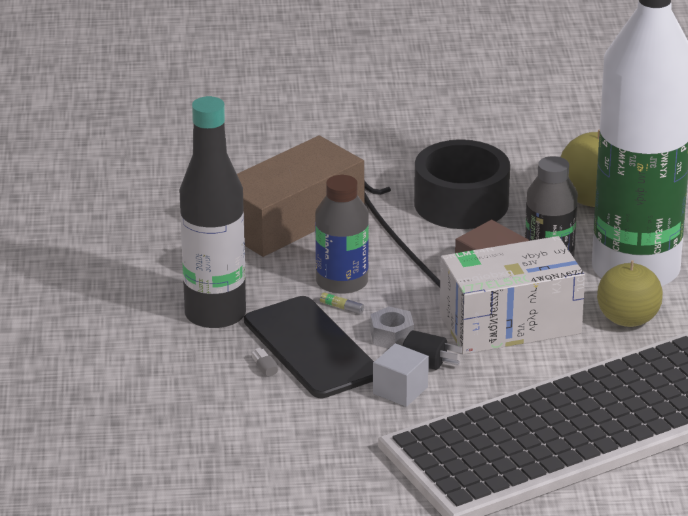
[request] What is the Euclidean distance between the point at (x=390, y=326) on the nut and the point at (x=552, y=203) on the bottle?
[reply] 0.2 m
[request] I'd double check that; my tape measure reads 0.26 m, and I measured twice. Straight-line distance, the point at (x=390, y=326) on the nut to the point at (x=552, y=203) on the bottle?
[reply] 0.26 m
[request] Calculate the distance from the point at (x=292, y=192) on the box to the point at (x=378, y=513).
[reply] 0.57 m
